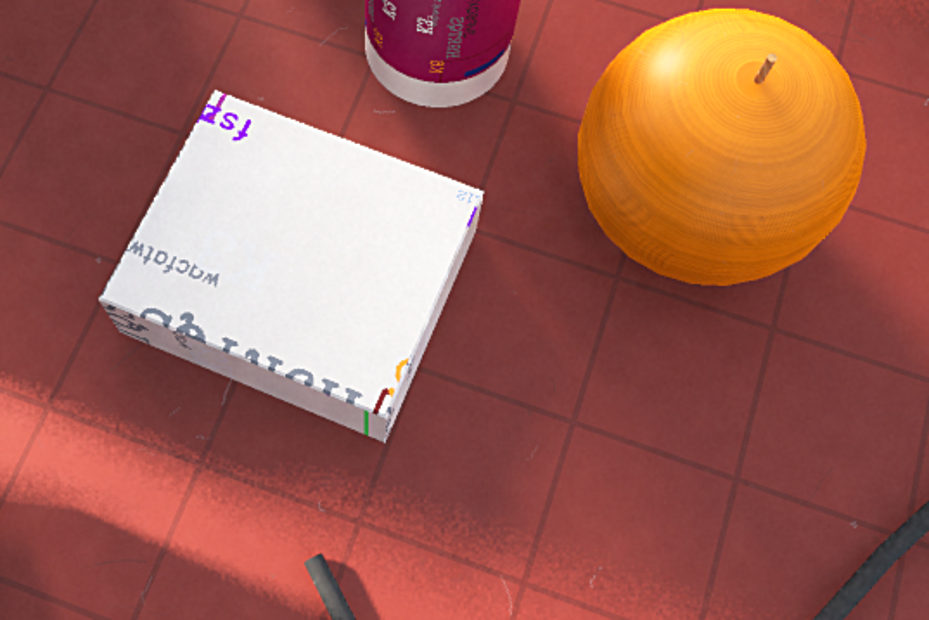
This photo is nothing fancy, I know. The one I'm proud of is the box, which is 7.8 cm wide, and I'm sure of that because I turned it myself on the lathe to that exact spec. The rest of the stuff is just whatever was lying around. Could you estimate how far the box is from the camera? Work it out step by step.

Real span = 7.8 cm (given)
Opposite edges: (155, 200), (436, 318)
Span in pixels = sqrt((436 - 155)^2 + (318 - 200)^2) = 305 px
Focal length ≈ 1060 px
Distance from the camera = focal length * real span / span in pixels = 1060 * 7.8 / 305 = 27.1 cm
